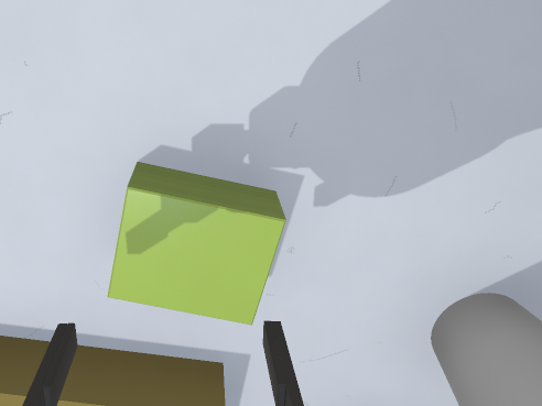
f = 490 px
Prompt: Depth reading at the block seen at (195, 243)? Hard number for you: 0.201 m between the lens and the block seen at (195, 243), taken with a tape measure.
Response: 0.201 m

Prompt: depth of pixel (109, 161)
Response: 0.215 m

